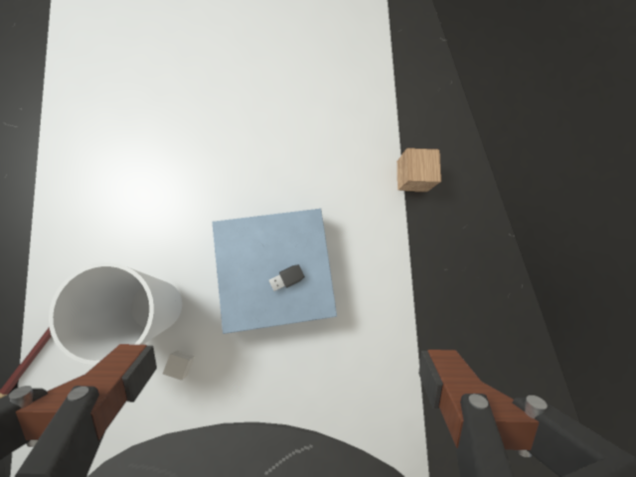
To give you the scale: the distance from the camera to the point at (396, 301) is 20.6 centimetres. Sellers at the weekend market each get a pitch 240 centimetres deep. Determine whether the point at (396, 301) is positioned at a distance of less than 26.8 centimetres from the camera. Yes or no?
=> Yes
